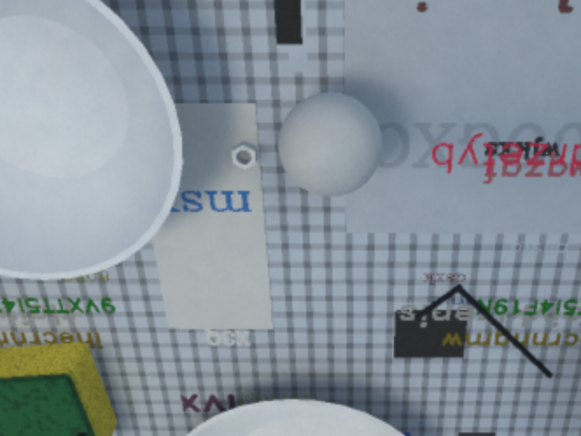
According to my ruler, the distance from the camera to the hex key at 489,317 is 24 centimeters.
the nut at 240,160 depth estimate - 22 centimeters
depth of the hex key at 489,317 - 24 centimeters
